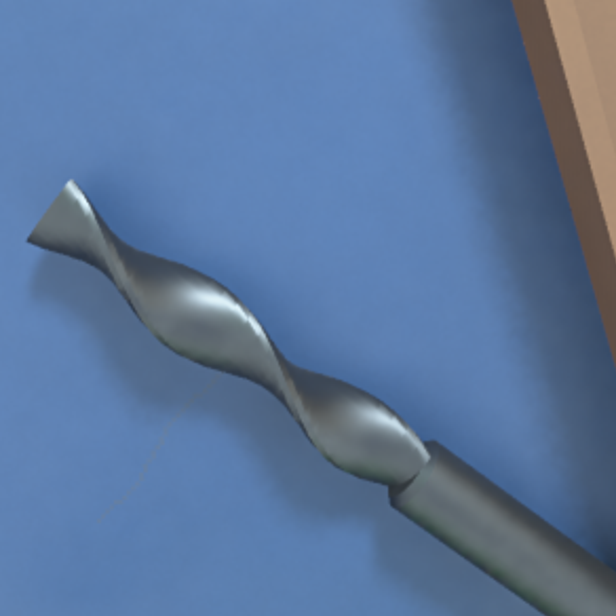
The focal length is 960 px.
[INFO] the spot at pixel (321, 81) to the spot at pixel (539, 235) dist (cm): 3.4
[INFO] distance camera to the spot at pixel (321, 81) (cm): 11.6
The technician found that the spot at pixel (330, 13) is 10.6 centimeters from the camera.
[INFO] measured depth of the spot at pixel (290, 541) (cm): 12.4
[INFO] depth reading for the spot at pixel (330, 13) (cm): 10.6
